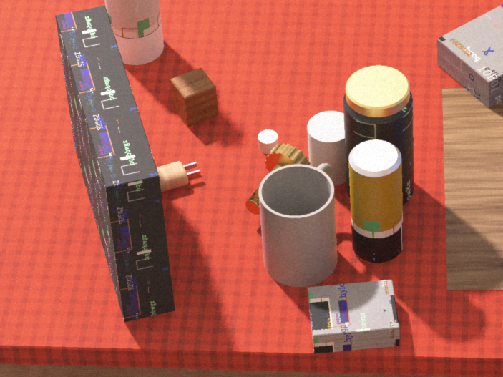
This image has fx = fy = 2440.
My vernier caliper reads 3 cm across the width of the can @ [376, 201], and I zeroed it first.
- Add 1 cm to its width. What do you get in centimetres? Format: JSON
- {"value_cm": 4}
